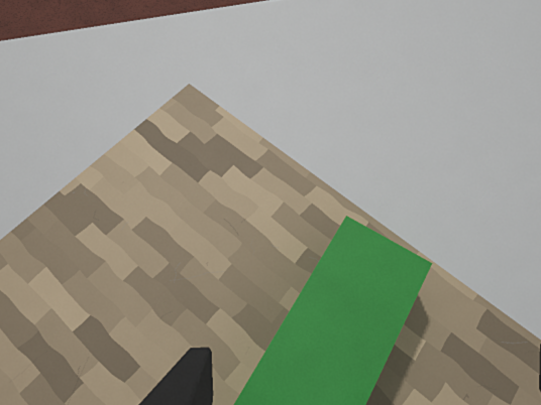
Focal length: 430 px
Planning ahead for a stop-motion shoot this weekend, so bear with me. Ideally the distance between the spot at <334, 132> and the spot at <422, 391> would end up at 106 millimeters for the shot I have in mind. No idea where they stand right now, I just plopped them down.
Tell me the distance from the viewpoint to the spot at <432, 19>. I'd say 300 millimeters.
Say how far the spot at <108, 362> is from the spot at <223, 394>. The distance is about 55 millimeters.
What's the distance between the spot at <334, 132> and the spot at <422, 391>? roughly 144 millimeters
